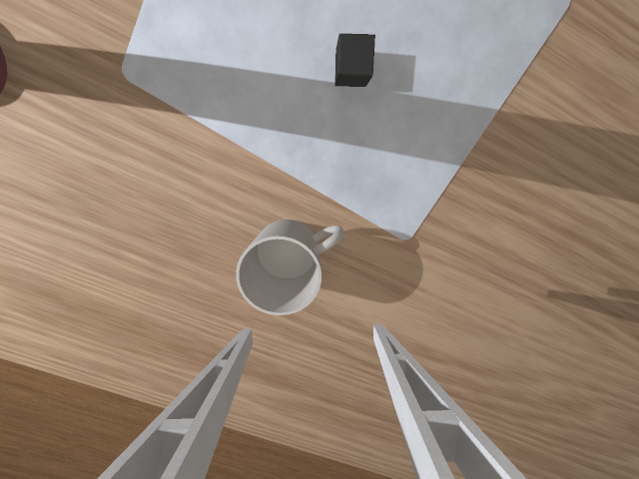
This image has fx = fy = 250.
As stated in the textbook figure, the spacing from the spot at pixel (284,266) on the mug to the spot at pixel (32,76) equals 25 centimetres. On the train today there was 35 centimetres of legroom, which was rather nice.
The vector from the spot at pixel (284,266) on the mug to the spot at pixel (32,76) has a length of 25 centimetres.
